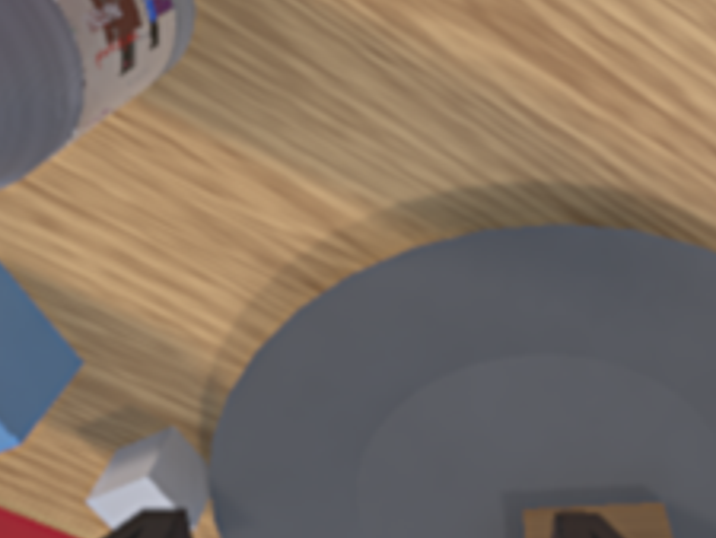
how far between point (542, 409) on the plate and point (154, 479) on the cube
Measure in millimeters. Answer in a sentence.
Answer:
The 3D distance between point (542, 409) on the plate and point (154, 479) on the cube comes to 125 millimetres.
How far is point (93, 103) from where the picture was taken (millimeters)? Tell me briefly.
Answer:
The depth of point (93, 103) is 158 millimetres.
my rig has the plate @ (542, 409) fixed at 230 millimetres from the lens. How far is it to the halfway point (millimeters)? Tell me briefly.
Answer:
It works out to 115 millimetres.
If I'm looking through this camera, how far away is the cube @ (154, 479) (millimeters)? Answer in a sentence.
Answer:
The range from the camera to the cube @ (154, 479) is 240 millimetres.
